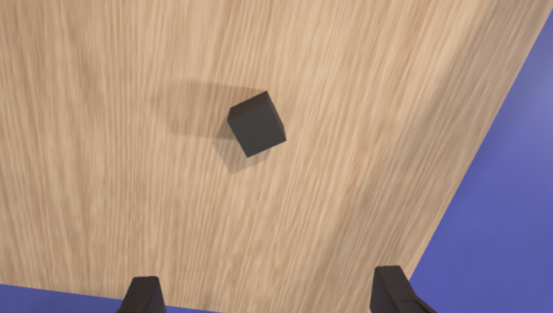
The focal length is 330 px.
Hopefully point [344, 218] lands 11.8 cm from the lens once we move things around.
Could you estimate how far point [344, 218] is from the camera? 29.2 cm
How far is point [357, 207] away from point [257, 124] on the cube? 12.6 cm
